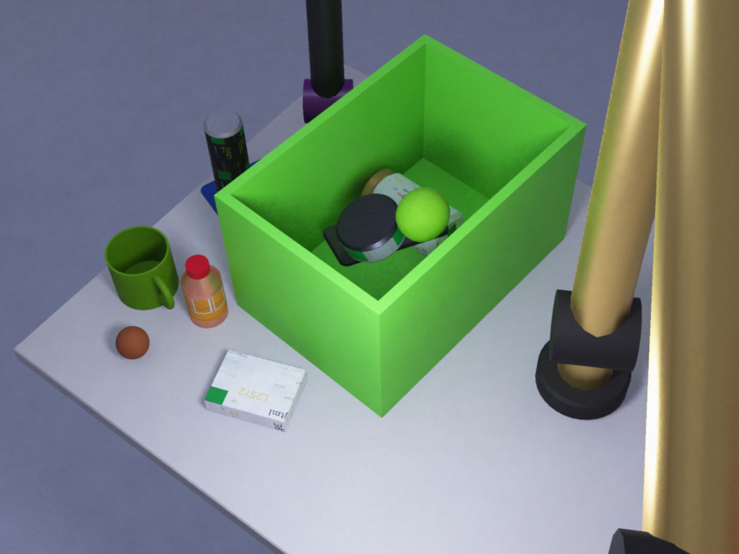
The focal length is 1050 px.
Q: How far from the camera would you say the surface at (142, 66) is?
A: 269.7 centimeters
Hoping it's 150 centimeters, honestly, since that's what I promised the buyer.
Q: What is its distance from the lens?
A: 269.7 centimeters
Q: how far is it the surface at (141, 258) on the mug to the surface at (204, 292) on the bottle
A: 16.4 centimeters
